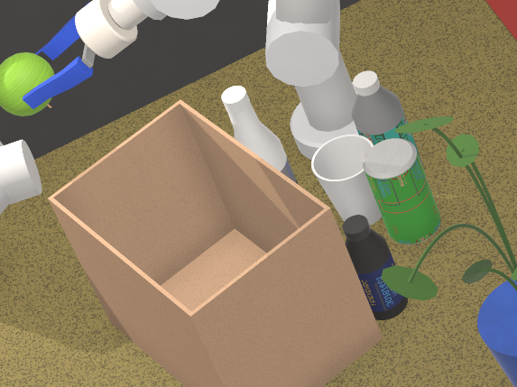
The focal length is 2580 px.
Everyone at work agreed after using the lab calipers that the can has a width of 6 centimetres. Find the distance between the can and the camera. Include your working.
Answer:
Actual span = 6.0 cm (as stated)
Edge pixels: (376, 201), (427, 182)
Span in pixels = √((427 − 376)² + (201 − 182)²) = 54 px
Distance from the camera = focal length × actual span ÷ span in pixels = 2580 × 6.0 ÷ 54 = 286.7 cm
